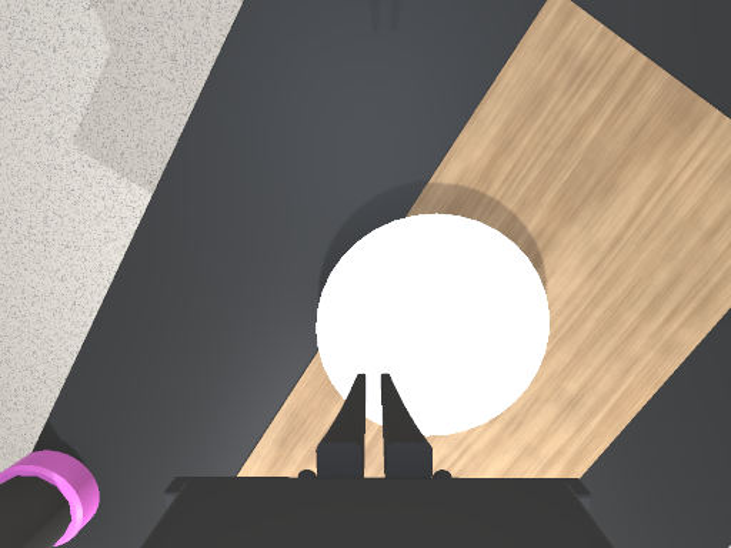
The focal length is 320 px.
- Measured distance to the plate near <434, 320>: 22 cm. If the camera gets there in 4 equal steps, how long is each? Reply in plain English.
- That would be 5.5 cm.
